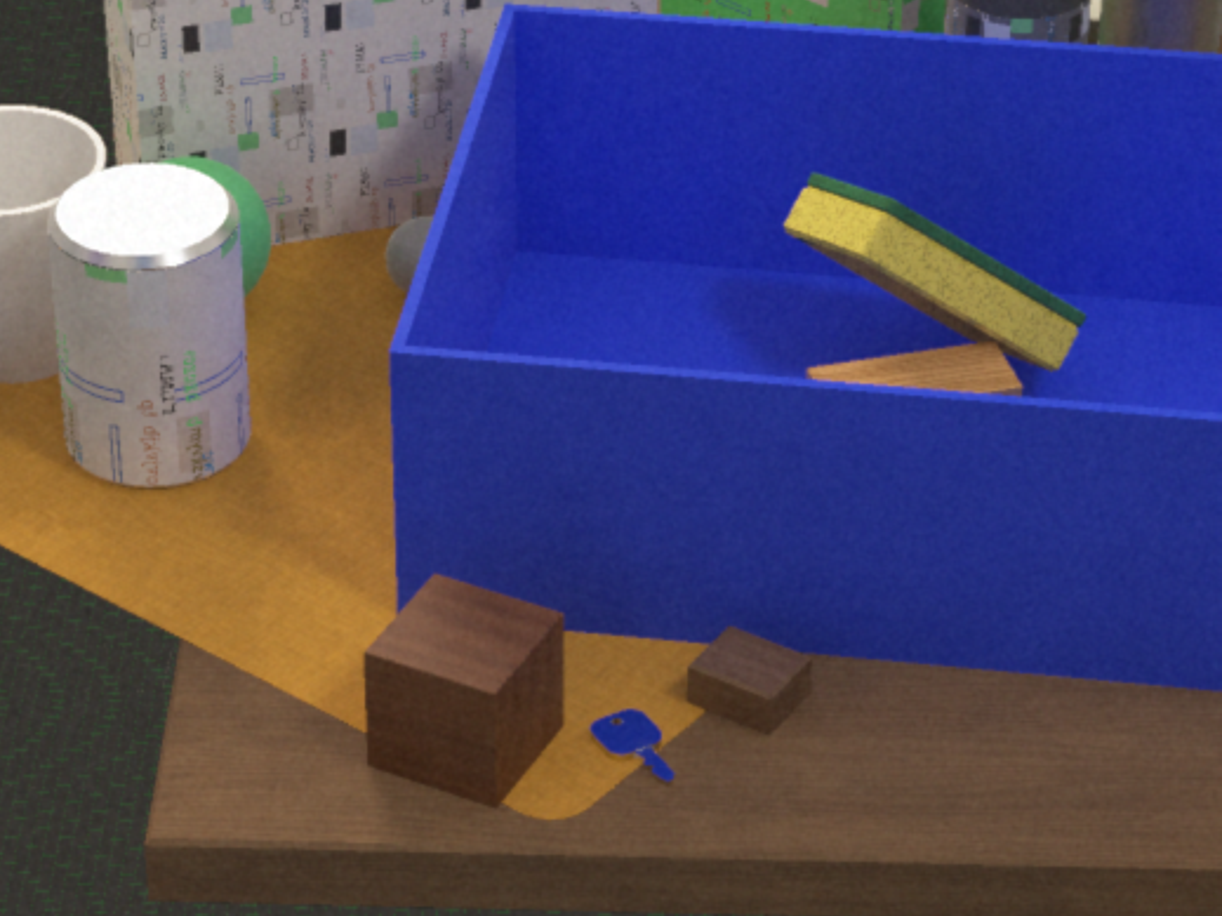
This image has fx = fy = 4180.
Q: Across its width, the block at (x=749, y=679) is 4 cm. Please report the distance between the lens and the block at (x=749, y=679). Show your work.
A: Physical size = 4.0 cm (as stated)
Endpoints: (697, 659), (802, 701)
Size in the image = √((802 − 697)² + (701 − 659)²) = 113 px
Depth = focal length × physical size ÷ size in the image = 4180 × 4.0 ÷ 113 = 148.0 cm
